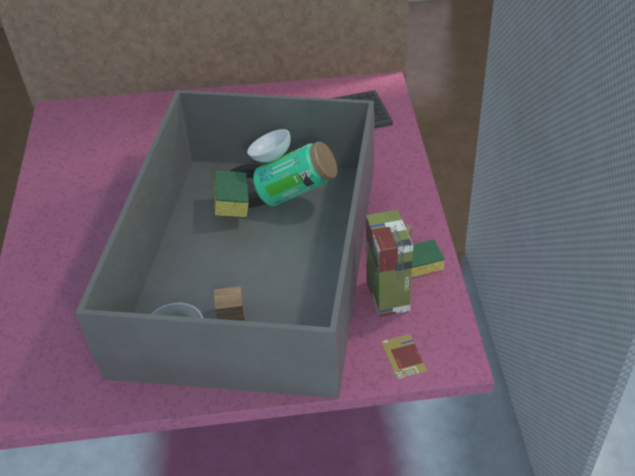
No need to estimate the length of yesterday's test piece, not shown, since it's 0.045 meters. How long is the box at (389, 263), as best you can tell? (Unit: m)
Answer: 0.18
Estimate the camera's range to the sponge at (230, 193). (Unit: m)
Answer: 1.56
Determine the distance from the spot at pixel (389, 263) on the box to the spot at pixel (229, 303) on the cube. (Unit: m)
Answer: 0.29
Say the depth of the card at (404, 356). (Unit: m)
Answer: 1.39
